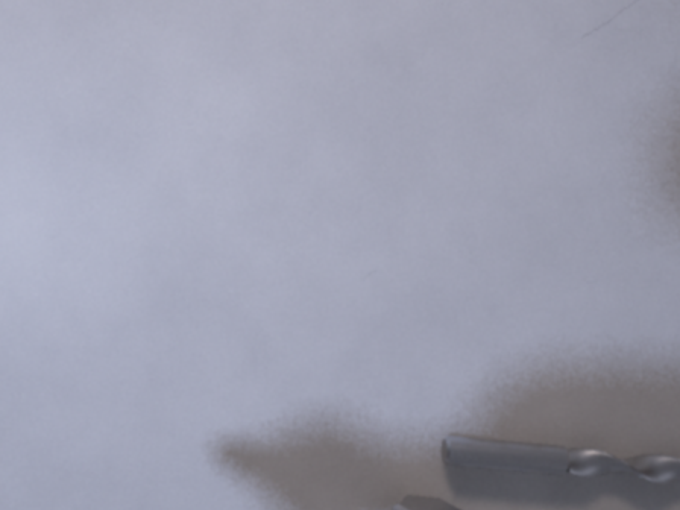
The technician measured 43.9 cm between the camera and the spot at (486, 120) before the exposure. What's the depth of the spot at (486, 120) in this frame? 43.9 cm
